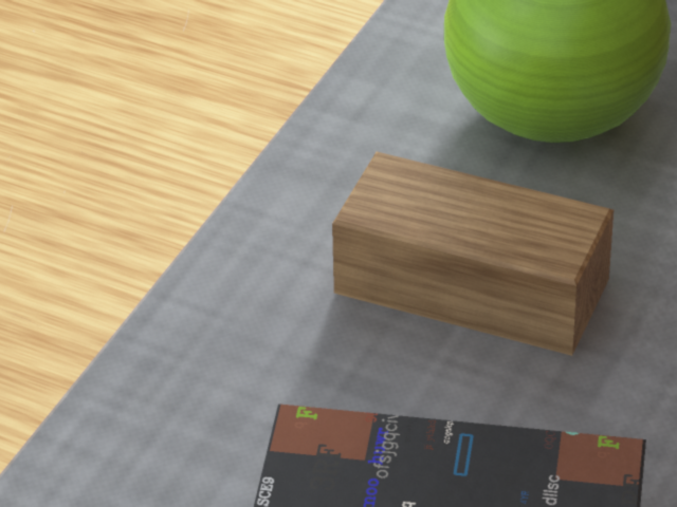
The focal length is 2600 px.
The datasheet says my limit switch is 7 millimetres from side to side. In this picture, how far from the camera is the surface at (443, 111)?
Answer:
735 millimetres
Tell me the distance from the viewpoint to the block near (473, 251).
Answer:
652 millimetres
